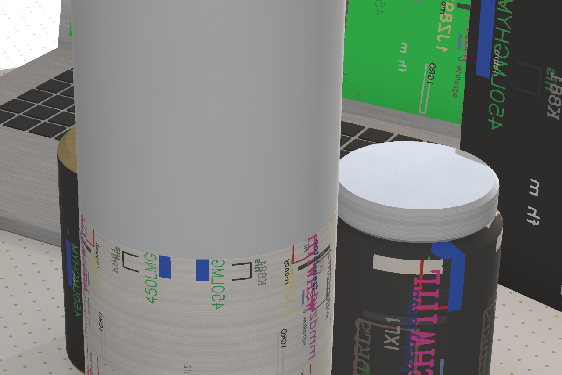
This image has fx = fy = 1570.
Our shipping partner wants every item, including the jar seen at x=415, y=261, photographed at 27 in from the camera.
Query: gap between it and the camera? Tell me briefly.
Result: The distance between the lens and the jar seen at x=415, y=261 is 24.4 in.
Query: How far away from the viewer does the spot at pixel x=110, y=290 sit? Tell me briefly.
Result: Seen from the camera, the spot at pixel x=110, y=290 lies at a depth of 20.2 in.
